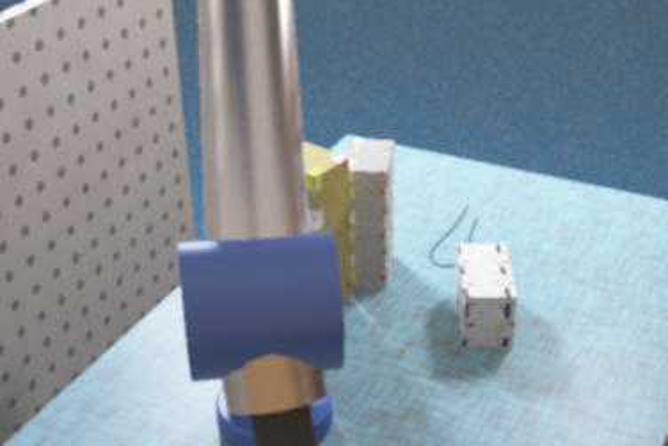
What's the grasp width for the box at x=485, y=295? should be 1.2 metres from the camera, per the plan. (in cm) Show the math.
Depth ≈ 146.8 cm
Edges: (455, 294), (516, 294)
Size in the image = 516 - 455 = 61 px
Focal length ≈ 1200 px
Actual size = depth · size in the image / focal length = 146.8 · 61 / 1200 = 7.5 cm
